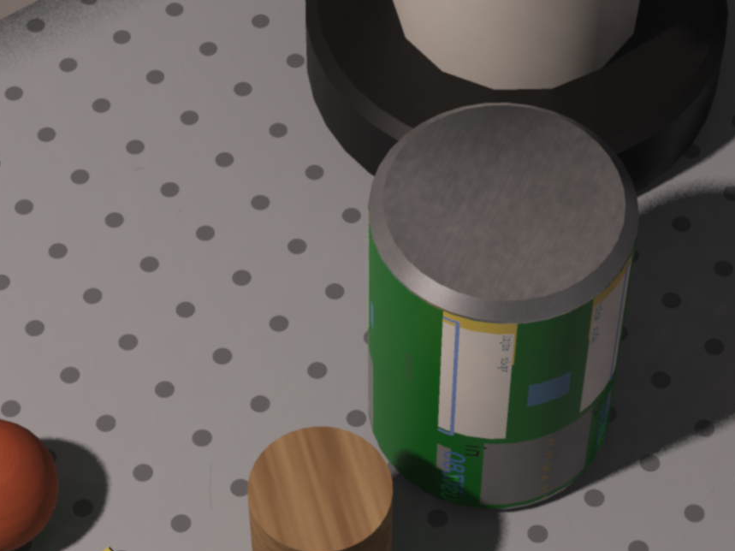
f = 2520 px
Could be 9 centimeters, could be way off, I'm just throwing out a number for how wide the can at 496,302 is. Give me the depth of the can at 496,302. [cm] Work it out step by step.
Physical size ≈ 7.2 cm
Edges: (368, 306), (625, 306)
Apparent size = 625 − 368 = 257 px
Depth = focal length × physical size ÷ apparent size = 2520 × 7.2 ÷ 257 = 70.6 cm
